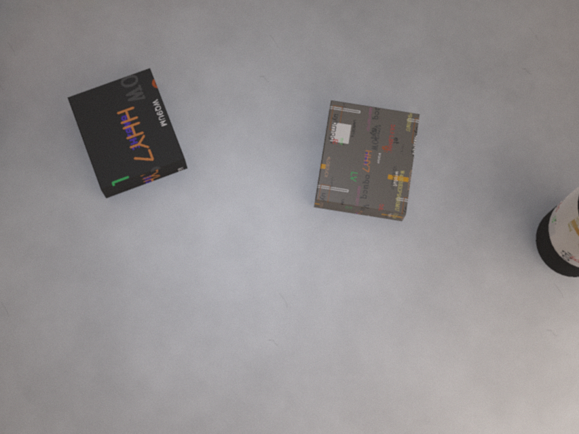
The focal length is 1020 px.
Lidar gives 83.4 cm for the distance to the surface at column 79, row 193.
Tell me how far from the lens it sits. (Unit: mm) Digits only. 834
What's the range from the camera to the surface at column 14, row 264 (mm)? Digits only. 820
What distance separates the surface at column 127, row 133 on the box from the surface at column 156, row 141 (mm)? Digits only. 25
